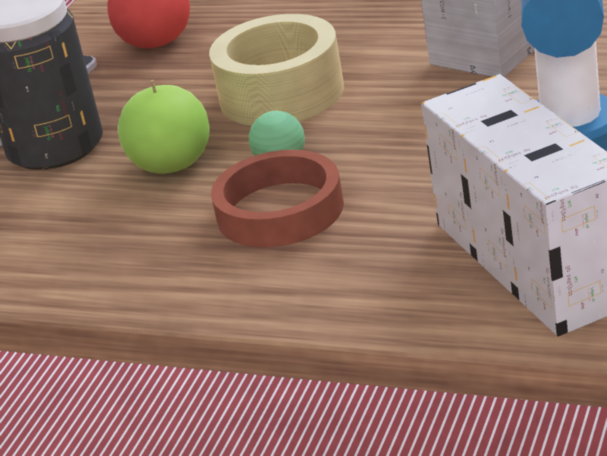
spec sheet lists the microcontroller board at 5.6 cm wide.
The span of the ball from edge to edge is 4 cm.
